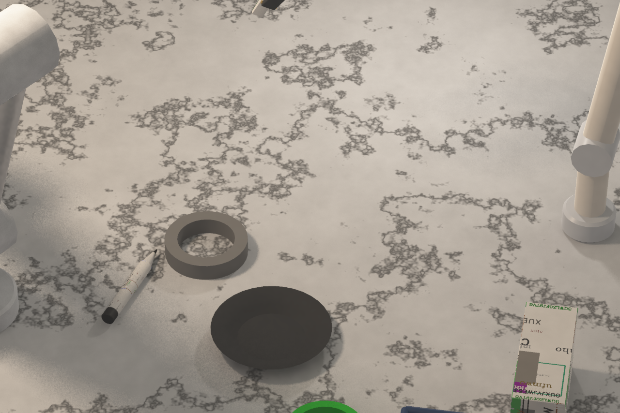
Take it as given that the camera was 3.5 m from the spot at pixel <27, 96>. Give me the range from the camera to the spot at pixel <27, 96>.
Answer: It's 3.5 m, as stated.
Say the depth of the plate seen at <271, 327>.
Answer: 3.14 m.
